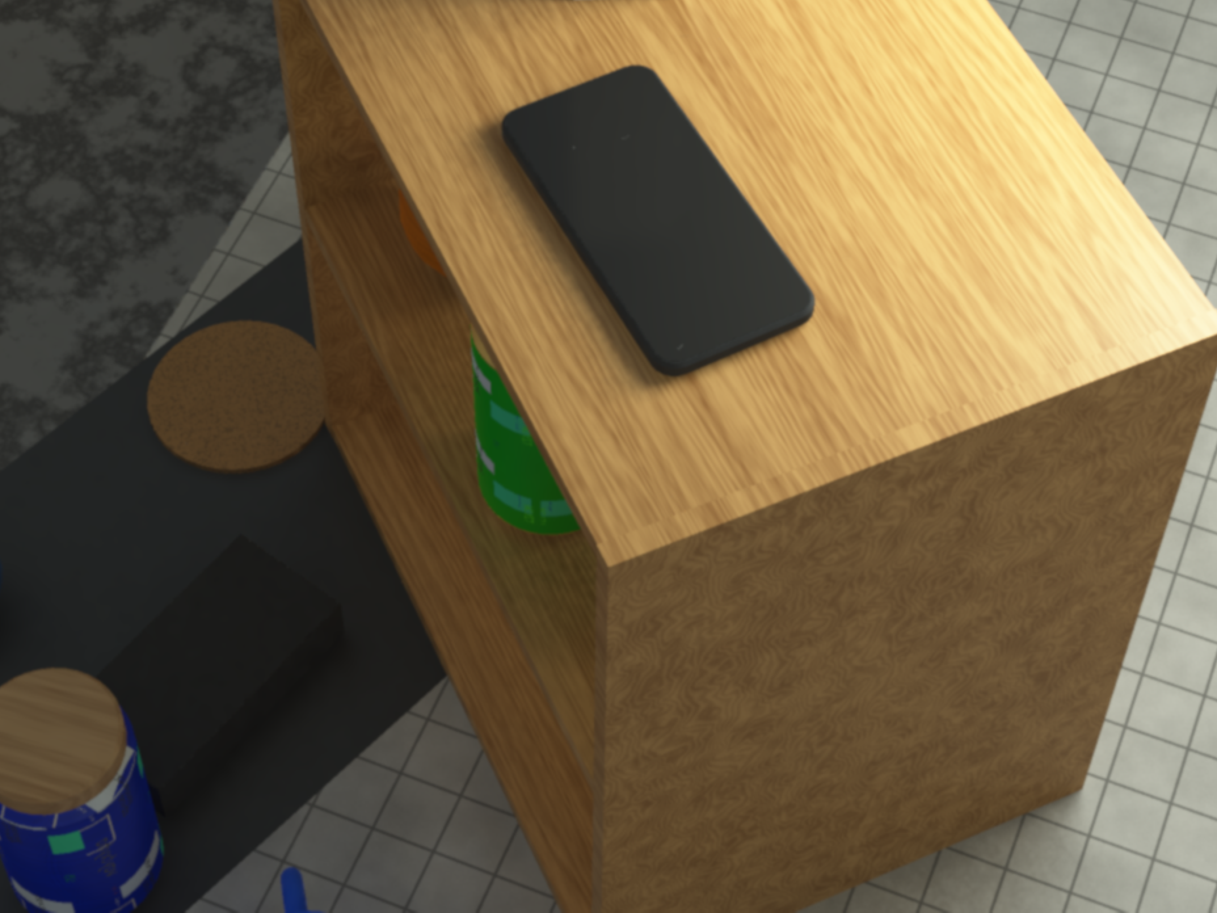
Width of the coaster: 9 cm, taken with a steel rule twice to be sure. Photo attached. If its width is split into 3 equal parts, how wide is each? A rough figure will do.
That comes to 3 cm.

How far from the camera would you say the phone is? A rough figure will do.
103 cm.

